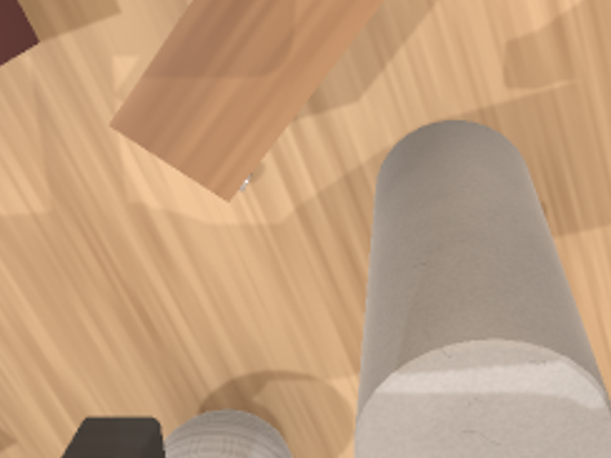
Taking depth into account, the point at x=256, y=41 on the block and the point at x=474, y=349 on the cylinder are 7 cm apart.
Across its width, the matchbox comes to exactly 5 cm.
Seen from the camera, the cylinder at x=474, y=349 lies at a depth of 11 cm.
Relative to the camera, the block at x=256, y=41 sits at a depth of 14 cm.
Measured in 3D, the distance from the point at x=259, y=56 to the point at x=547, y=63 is 7 cm.
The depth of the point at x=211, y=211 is 20 cm.
